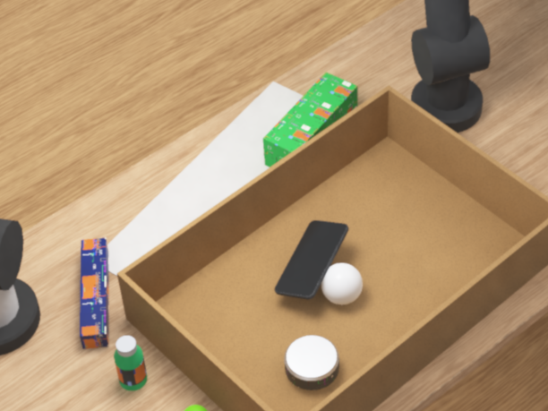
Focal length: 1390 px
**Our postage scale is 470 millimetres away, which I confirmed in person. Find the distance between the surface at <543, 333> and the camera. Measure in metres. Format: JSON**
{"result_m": 3.21}

